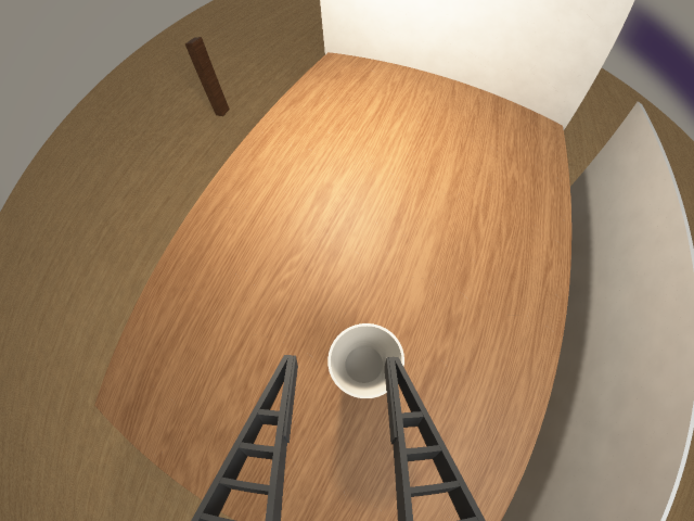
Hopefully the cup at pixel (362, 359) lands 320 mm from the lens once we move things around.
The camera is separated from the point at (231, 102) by 1785 mm.
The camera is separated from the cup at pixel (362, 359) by 425 mm.
